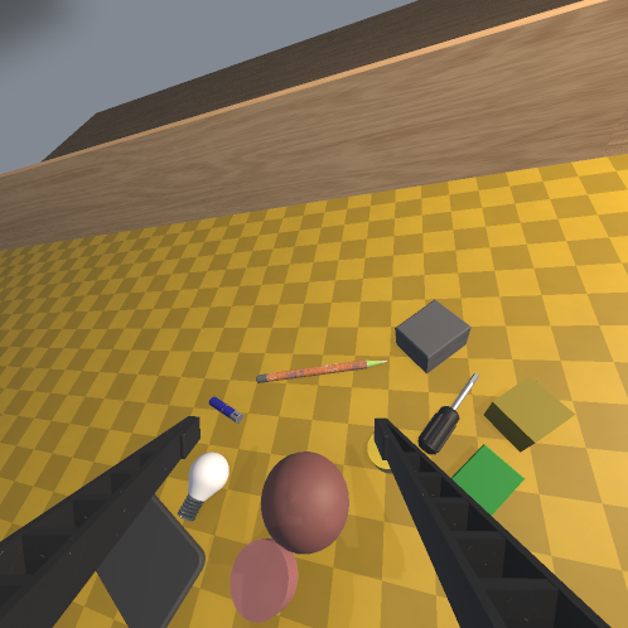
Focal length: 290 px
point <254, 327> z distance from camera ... 373 mm
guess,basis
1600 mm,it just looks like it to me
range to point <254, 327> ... 373 mm
